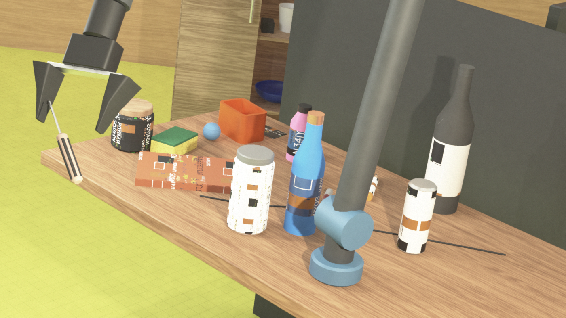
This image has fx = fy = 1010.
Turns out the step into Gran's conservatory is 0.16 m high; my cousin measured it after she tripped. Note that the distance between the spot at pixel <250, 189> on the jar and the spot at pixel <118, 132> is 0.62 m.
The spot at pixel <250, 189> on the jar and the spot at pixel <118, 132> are 0.62 m apart.
